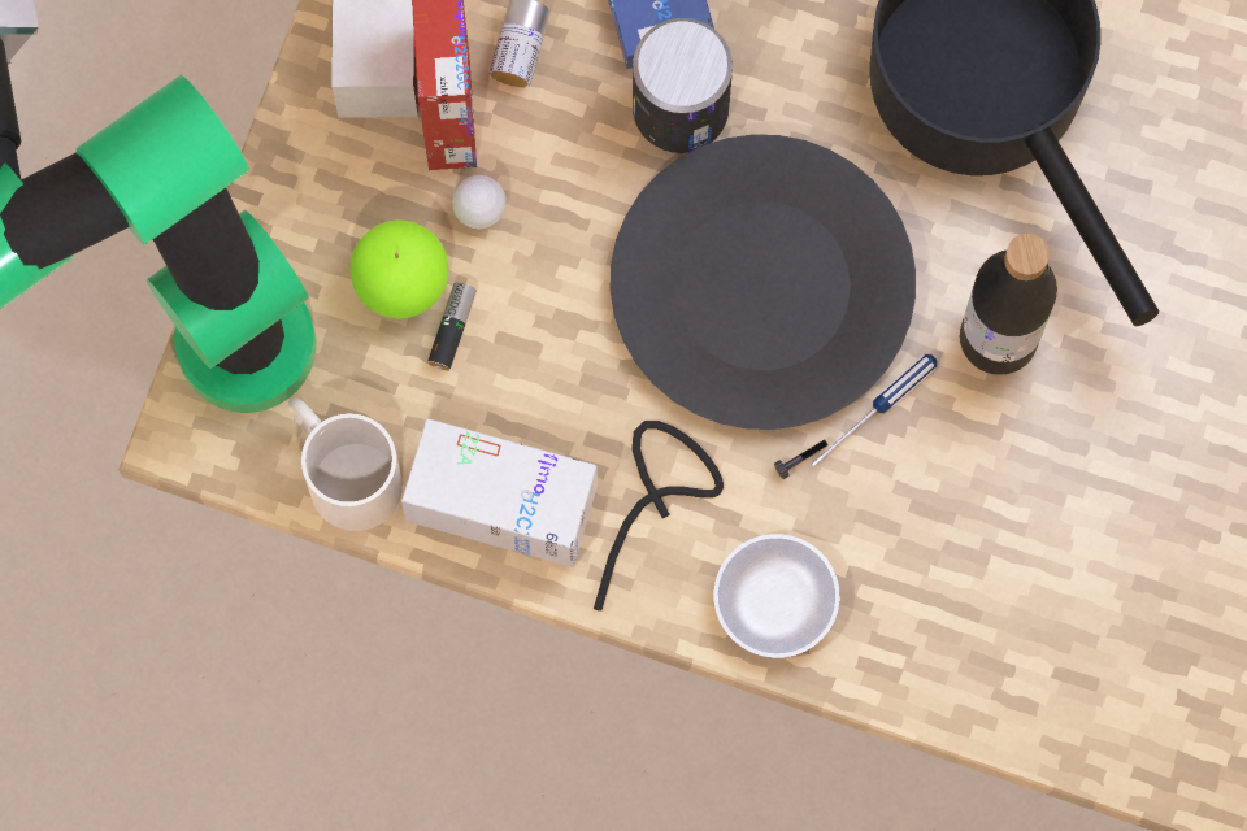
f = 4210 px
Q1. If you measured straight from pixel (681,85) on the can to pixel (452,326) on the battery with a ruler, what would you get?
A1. approx. 25 cm

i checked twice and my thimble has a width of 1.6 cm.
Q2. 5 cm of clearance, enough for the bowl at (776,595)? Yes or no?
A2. no

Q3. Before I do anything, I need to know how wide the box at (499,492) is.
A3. approx. 8 cm

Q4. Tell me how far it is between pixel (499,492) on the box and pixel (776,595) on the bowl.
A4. approx. 22 cm

